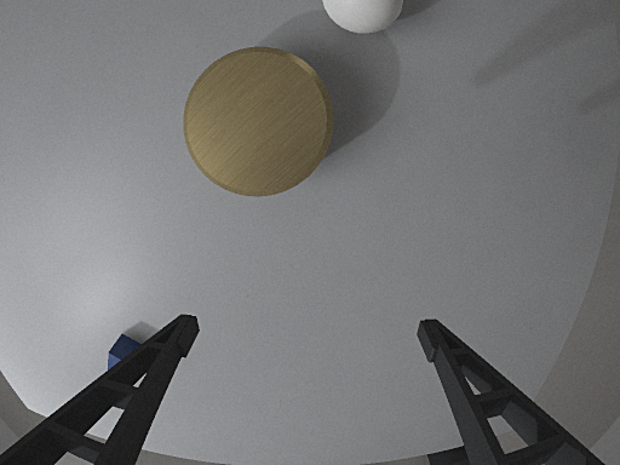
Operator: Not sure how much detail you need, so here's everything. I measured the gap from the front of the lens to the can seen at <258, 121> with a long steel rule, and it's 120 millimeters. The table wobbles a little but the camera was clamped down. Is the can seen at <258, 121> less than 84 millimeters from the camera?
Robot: No
